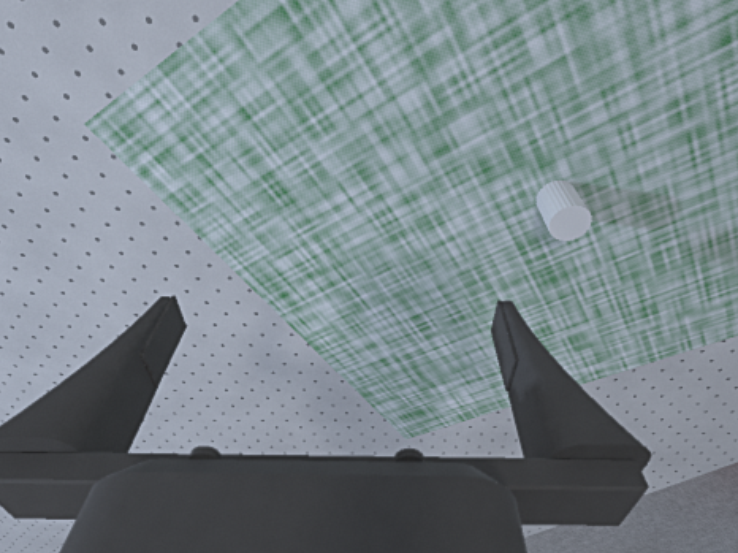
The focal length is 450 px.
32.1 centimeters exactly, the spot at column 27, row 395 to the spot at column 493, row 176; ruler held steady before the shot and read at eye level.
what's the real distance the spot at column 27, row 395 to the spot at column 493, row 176 32.1 centimeters.
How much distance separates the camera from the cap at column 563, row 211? 17.5 centimeters.
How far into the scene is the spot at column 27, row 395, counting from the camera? 30.4 centimeters.
